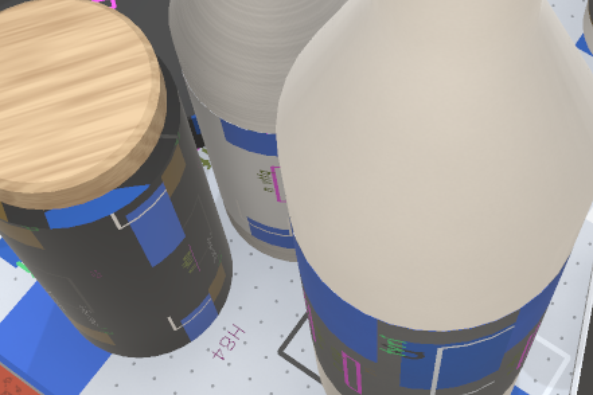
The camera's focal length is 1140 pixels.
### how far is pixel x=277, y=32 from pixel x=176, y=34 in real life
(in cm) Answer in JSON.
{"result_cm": 4}

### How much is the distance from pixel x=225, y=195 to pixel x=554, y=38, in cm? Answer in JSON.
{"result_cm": 22}

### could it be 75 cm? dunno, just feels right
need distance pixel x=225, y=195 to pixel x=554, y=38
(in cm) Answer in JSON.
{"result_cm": 22}

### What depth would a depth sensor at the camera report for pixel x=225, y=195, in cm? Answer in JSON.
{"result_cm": 42}

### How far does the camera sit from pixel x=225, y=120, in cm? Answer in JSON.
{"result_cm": 34}

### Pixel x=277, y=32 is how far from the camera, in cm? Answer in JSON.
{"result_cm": 31}

